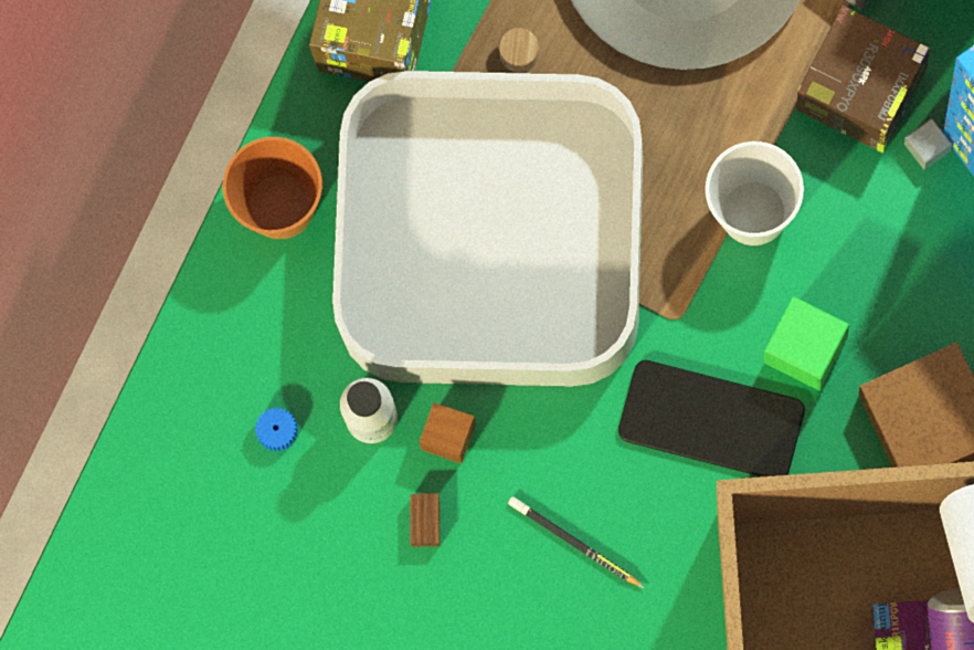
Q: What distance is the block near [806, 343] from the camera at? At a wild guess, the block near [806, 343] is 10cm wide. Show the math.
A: Actual size ≈ 5.8 cm
Endpoints: (776, 328), (835, 358)
Size in pixels = sqrt((835 - 776)^2 + (358 - 328)^2) = 66 px
Focal length ≈ 4720 px
Depth = focal length * actual size / size in pixels = 4720 * 5.8 / 66 = 414.8 cm
